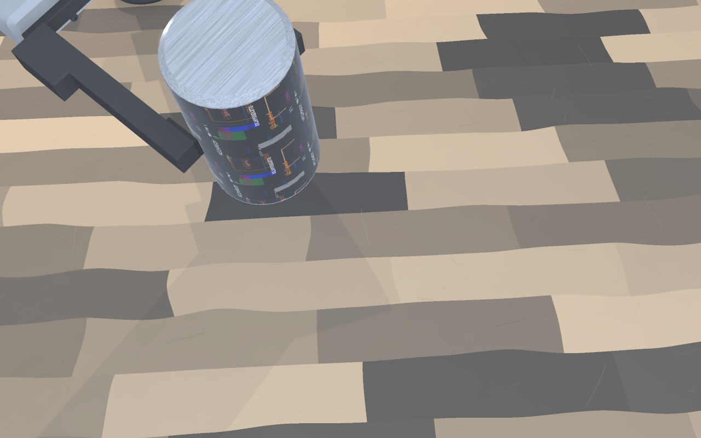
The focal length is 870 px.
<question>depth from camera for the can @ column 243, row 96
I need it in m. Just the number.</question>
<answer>0.398</answer>
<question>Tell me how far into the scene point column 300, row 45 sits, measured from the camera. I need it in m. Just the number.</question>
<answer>0.476</answer>
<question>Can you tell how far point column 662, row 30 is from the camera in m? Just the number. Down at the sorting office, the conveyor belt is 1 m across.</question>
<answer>0.855</answer>
